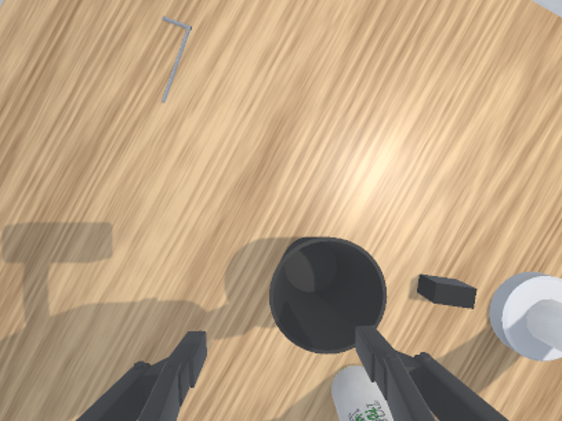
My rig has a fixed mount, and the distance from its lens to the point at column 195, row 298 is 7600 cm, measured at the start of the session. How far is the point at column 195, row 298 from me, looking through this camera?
It looks closer to 31 cm, so I'd double-check that 7600 cm.
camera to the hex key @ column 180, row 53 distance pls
About 29.1 cm.
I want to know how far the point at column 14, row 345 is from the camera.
The depth is 30.5 cm.
